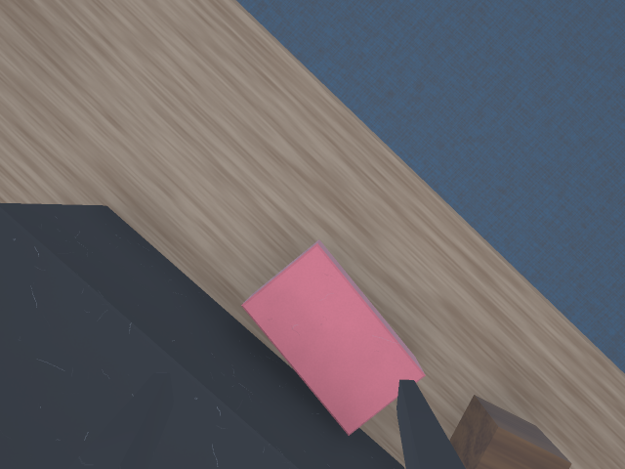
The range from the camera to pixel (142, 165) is 24 centimetres.
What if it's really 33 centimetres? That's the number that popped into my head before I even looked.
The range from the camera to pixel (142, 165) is 24 centimetres.
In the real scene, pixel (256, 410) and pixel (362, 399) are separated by 5.7 centimetres, point to point.
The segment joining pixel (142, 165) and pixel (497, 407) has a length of 21.9 centimetres.
